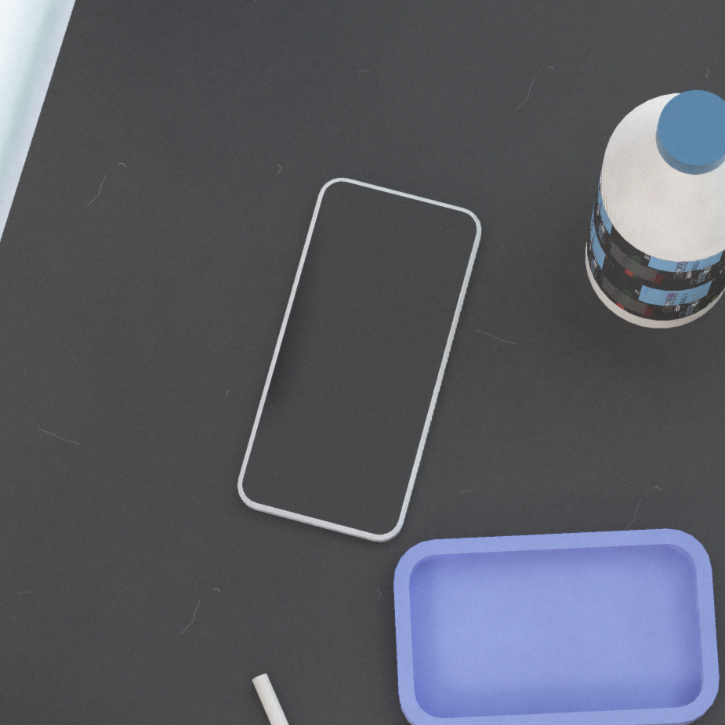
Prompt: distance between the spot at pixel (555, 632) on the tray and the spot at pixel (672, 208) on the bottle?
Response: ~0.22m.

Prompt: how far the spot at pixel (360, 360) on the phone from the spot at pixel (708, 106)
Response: ~0.24m.

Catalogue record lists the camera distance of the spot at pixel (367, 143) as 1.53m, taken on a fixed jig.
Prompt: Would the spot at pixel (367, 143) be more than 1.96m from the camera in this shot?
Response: No.

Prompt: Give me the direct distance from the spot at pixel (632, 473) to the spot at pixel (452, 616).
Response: ~0.11m.

